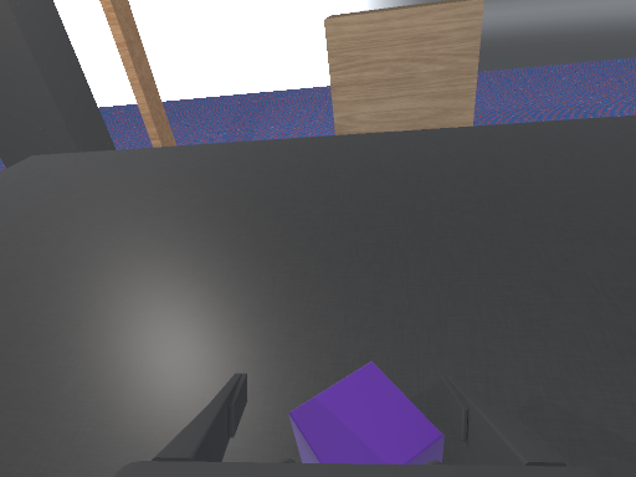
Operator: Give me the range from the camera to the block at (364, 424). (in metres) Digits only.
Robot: 0.155
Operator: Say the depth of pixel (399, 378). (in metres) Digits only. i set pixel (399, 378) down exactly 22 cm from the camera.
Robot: 0.22
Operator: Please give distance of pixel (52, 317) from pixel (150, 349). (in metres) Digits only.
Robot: 0.102
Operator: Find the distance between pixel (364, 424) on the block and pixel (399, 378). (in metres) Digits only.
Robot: 0.071
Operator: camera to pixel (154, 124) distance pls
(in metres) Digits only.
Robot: 1.555
